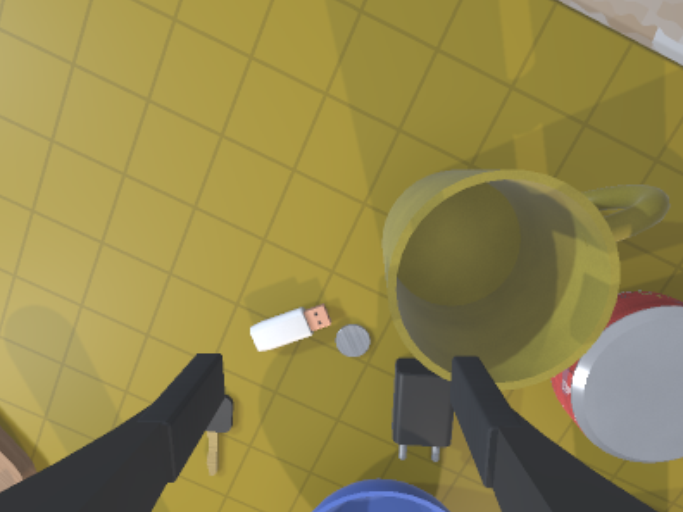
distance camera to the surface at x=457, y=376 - 12.2 centimeters
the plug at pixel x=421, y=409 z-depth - 22.8 centimeters
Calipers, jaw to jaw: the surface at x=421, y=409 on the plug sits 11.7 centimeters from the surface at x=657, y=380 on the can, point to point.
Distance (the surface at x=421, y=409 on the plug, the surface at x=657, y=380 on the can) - 11.7 centimeters
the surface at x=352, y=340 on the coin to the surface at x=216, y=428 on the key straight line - 10.4 centimeters
